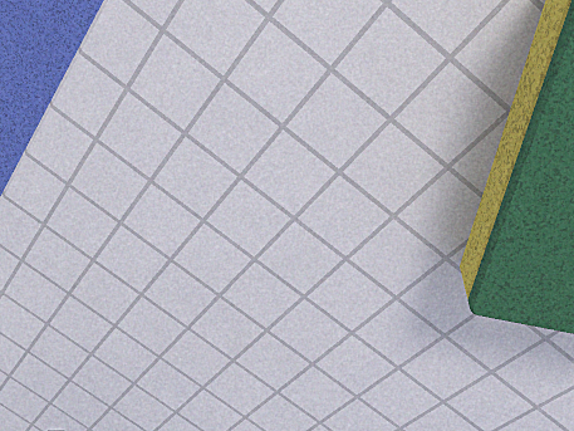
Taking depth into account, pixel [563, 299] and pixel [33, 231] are 21.8 cm apart.
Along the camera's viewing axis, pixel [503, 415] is 23.8 cm out.
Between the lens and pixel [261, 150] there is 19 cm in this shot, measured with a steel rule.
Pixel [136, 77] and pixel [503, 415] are 21.1 cm apart.
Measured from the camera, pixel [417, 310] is 21.4 cm away.
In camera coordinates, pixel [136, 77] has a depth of 18.4 cm.
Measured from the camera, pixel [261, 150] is 19 cm away.
